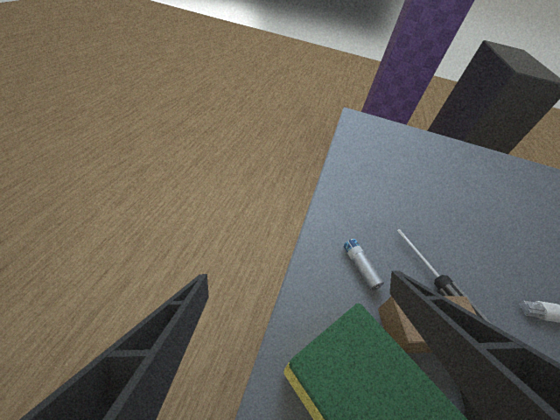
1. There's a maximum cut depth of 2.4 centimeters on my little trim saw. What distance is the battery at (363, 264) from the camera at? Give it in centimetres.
24.6 centimeters.
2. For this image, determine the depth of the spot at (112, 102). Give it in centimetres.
206.5 centimeters.
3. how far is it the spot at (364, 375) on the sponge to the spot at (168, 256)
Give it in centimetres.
122.5 centimeters.
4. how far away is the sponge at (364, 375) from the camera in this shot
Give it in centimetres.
16.9 centimeters.
